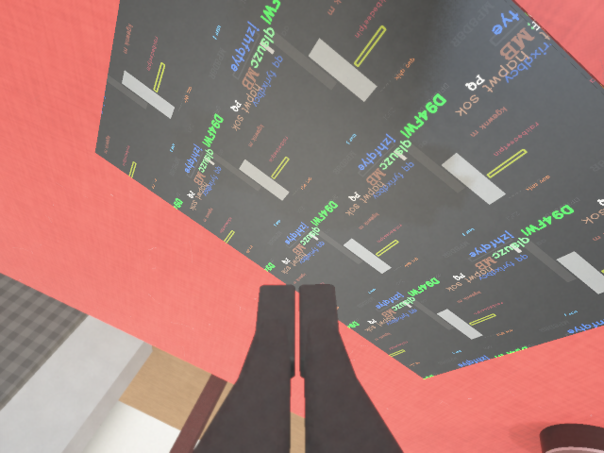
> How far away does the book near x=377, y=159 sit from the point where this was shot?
About 0.147 m.
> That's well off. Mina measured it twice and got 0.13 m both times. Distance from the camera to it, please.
0.13 m.
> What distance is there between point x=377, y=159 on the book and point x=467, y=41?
About 0.045 m.
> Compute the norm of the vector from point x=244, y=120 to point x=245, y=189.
About 0.034 m.
